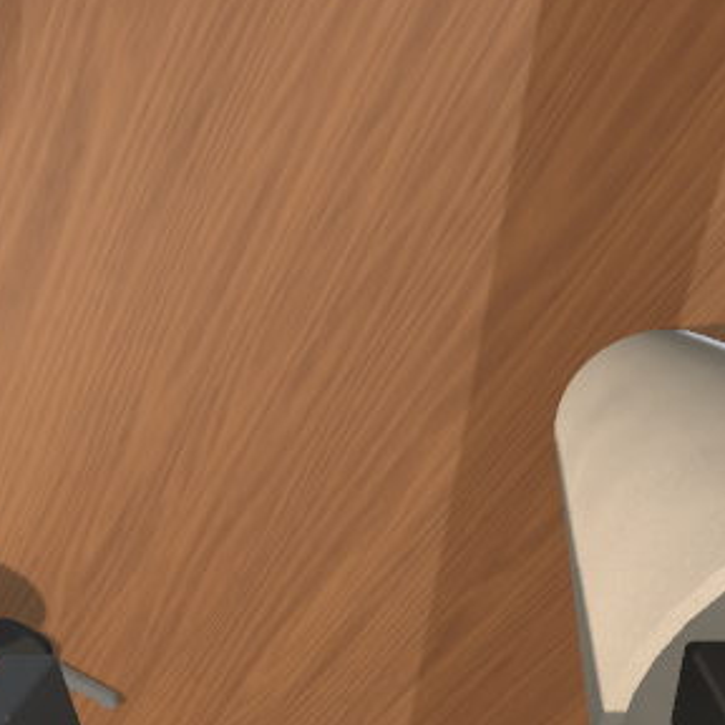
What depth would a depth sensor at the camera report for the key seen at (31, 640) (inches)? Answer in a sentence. The camera depth at the key seen at (31, 640) is 8.8 inches.
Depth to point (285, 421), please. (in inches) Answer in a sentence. The camera sees point (285, 421) at a depth of 7.5 inches.
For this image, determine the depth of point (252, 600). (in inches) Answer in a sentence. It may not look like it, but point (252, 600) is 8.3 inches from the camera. The camera is separated from point (252, 600) by 8.3 inches.
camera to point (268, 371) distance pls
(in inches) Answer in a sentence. The distance from the camera to point (268, 371) is 7.3 inches.
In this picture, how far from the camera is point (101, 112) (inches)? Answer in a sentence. Relative to the camera, point (101, 112) sits at a depth of 6.8 inches.
